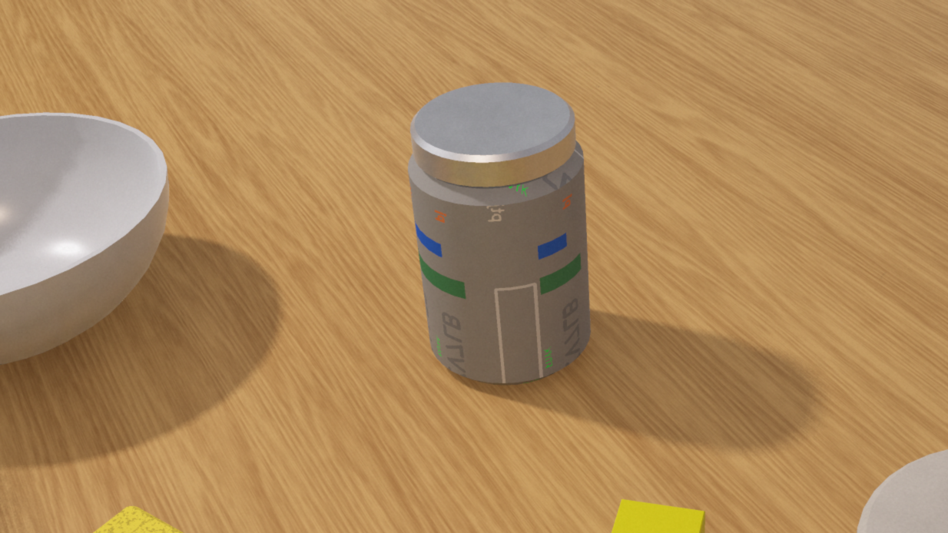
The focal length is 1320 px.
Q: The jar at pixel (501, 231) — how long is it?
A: 13 cm end to end.
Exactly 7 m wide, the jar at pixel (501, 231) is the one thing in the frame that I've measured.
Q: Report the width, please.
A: That 7 m doesn't fit this picture. I'd estimate 7 cm.
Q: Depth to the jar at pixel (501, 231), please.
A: Maybe 53 cm.
